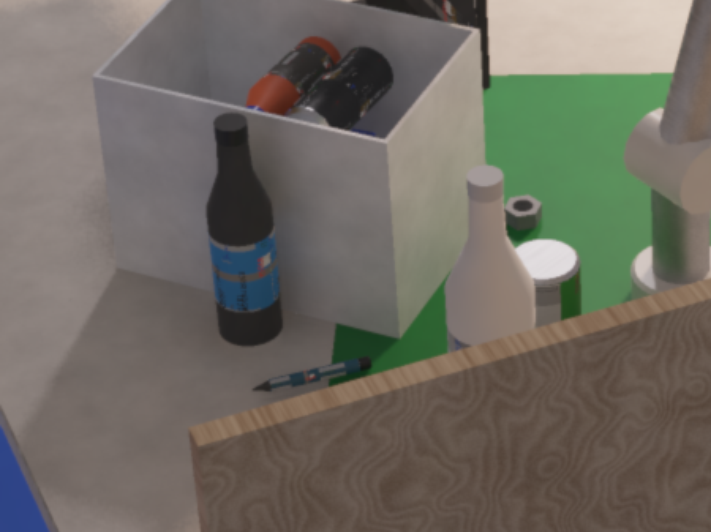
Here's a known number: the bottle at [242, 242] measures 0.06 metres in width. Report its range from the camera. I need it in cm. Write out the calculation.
Real span ≈ 6.0 cm (your figure)
Edges: (209, 232), (272, 226)
Span in pixels = sqrt((272 - 209)^2 + (232 - 226)^2) = 63 px
Focal length ≈ 3120 px
Depth = focal length * real span / span in pixels = 3120 * 6.0 / 63 = 297.1 cm
